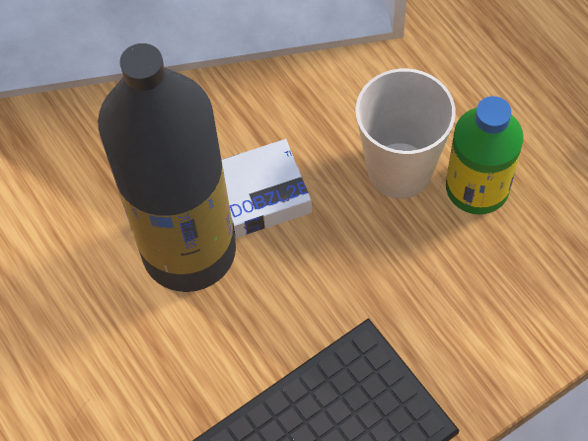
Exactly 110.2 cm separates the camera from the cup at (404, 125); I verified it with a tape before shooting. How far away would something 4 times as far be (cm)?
440.8 cm.
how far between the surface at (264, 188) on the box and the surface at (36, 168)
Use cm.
Approx. 21.3 cm.
